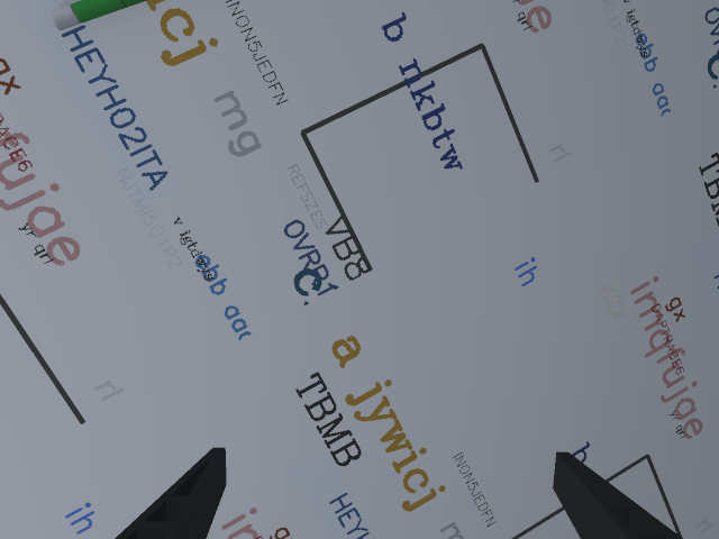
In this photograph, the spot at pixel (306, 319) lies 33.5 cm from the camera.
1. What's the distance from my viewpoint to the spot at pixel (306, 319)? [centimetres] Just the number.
33.5
